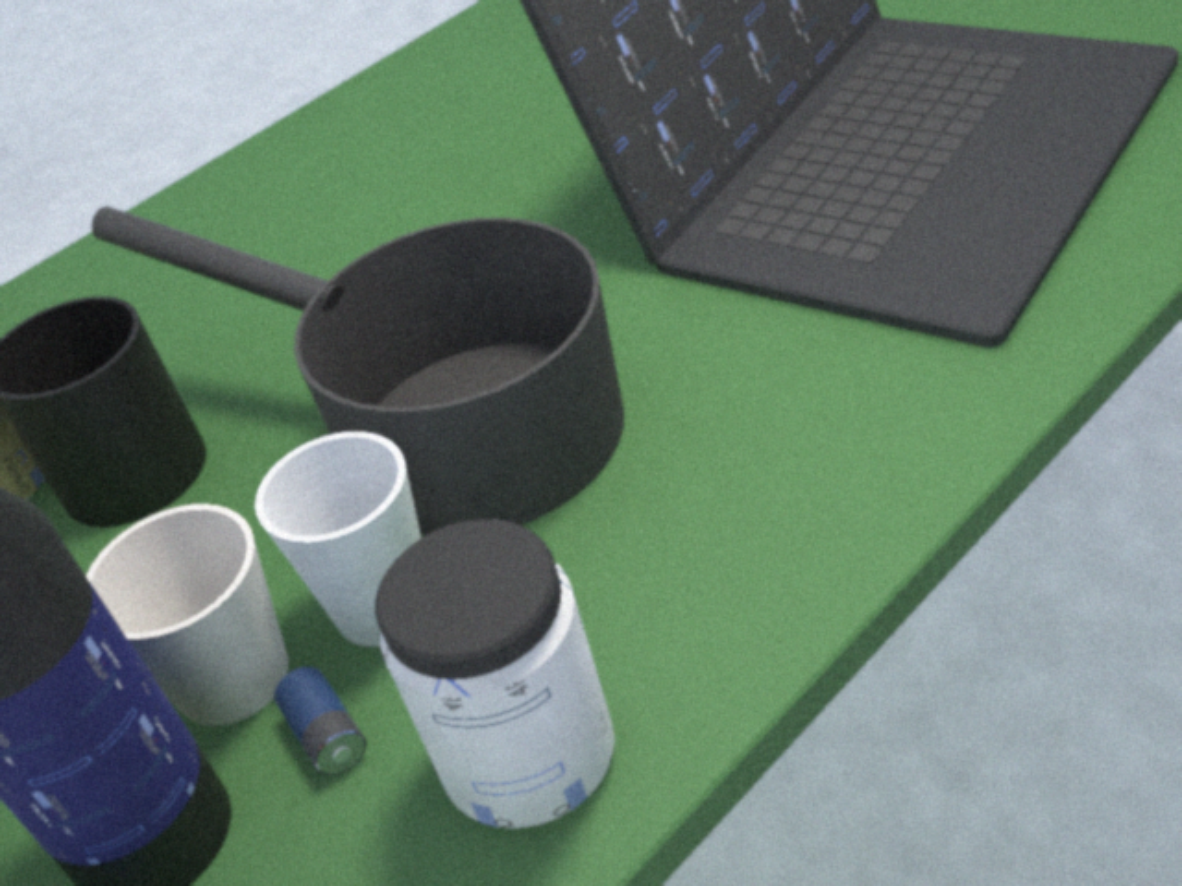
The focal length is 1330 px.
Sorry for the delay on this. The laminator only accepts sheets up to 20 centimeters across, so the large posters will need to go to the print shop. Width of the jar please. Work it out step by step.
Depth ≈ 54.4 cm
Edge pixels: (410, 714), (584, 633)
Size in the image = √((584 − 410)² + (714 − 633)²) = 192 px
Actual size = depth × size in the image ÷ focal length = 54.4 × 192 ÷ 1330 = 7.9 cm
